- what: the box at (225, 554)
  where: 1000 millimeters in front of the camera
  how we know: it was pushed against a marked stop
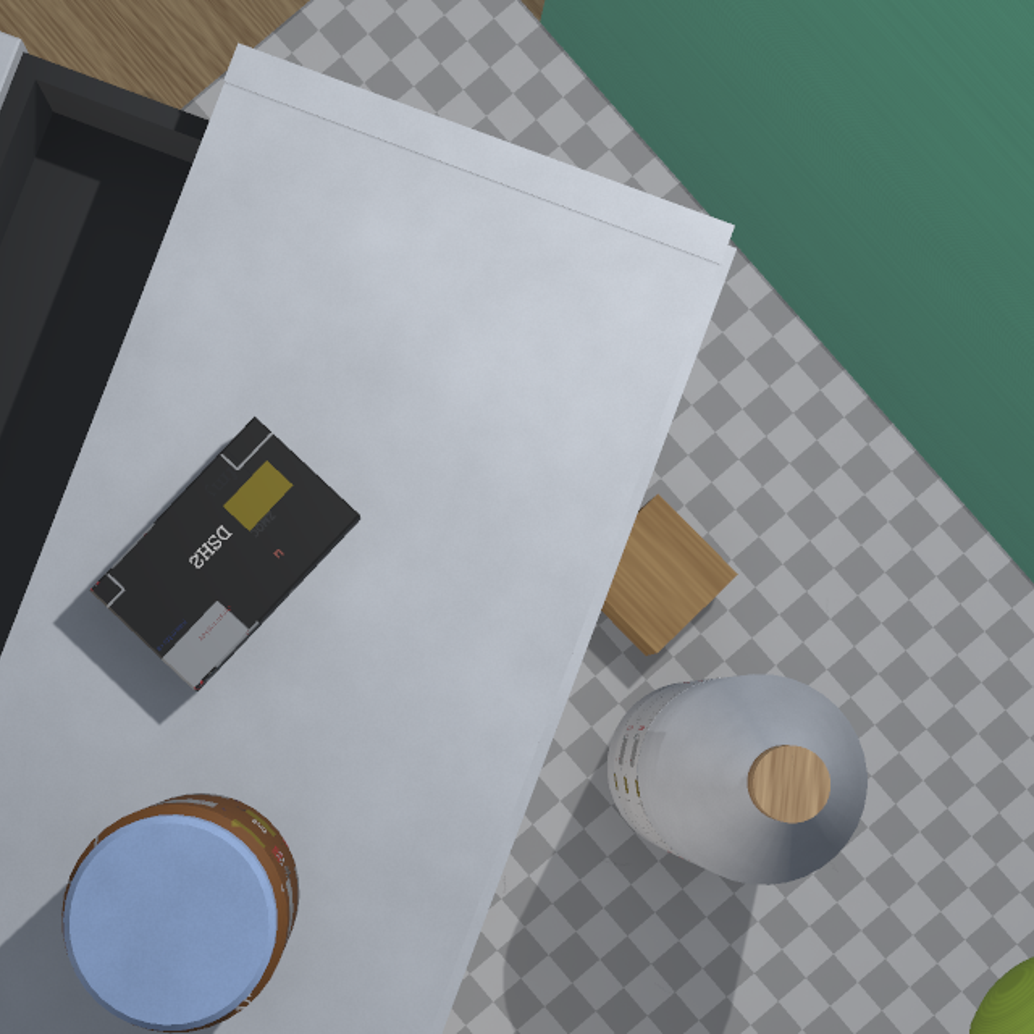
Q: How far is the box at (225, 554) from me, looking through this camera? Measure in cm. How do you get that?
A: Distance = 100.0 cm (given)
So the depth is 100.0 cm.
